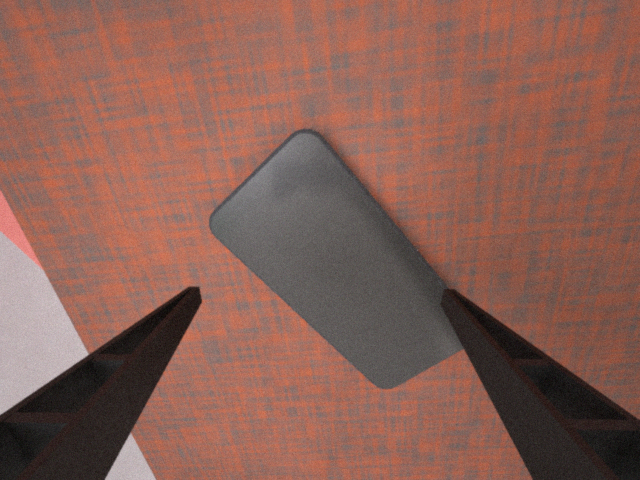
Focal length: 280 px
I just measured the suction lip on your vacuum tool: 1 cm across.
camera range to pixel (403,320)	16 cm
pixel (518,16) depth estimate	11 cm
